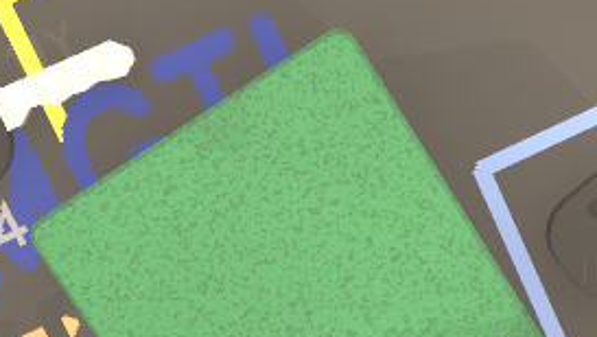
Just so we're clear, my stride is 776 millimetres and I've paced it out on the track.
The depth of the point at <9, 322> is 188 millimetres.
